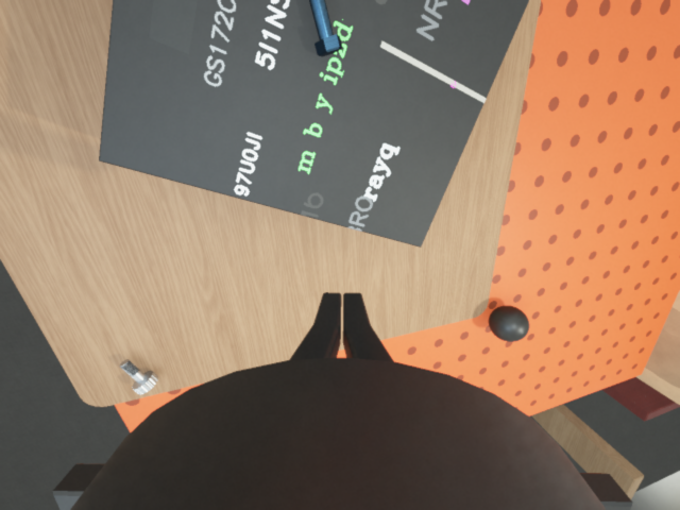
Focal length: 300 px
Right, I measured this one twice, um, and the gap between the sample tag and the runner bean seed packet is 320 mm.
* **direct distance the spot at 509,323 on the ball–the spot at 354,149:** 277 mm
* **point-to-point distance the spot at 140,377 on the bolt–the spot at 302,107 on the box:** 262 mm
